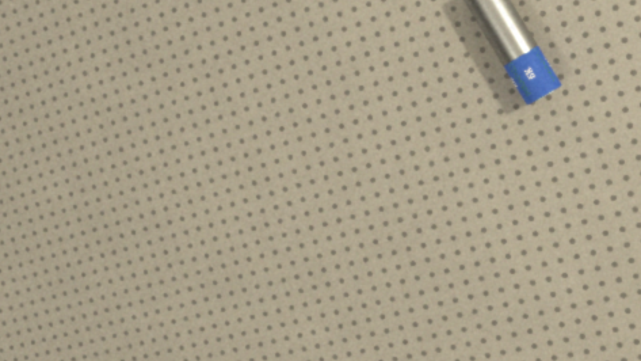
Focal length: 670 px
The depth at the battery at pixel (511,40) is 35.5 cm.
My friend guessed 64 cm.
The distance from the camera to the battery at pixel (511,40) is 35.5 cm.
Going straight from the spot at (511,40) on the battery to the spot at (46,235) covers 32.8 cm.
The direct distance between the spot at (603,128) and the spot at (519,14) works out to 7.8 cm.
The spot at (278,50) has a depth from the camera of 40.8 cm.
